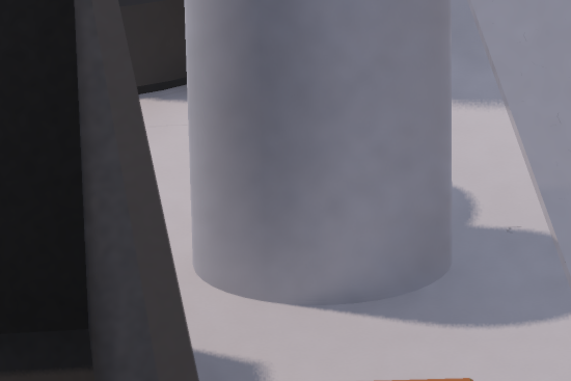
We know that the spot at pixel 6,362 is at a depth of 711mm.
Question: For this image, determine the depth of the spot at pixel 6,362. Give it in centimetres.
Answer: 71.1 cm

